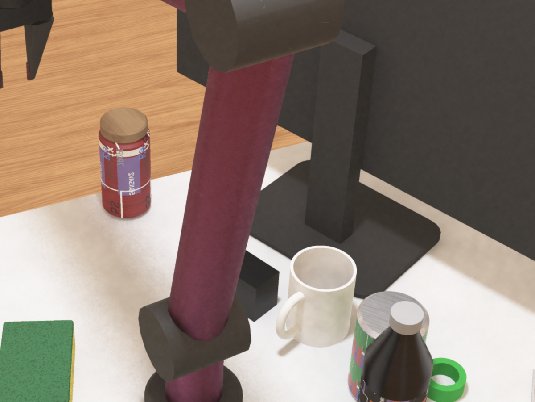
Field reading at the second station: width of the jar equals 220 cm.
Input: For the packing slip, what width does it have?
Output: Roughly 6 cm. The 220 cm figure must have the wrong number or unit.
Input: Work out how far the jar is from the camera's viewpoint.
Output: 137 cm
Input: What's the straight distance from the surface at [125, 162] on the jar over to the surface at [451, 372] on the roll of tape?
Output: 45 cm
